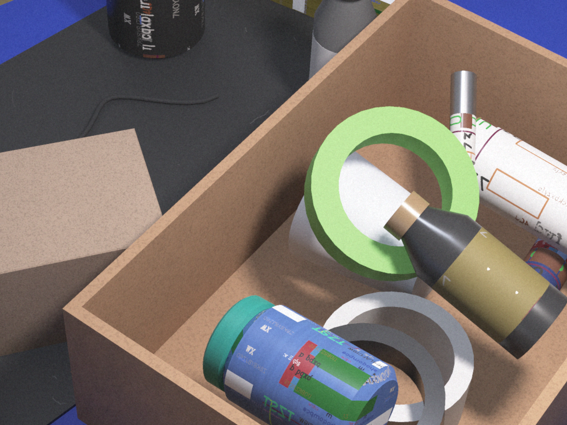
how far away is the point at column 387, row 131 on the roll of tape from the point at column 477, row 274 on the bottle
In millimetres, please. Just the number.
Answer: 122
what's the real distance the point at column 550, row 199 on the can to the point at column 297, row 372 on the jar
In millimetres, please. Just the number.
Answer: 254
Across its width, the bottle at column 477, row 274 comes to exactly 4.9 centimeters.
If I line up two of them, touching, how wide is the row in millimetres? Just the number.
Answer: 98
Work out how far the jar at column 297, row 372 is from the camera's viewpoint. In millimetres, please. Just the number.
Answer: 740
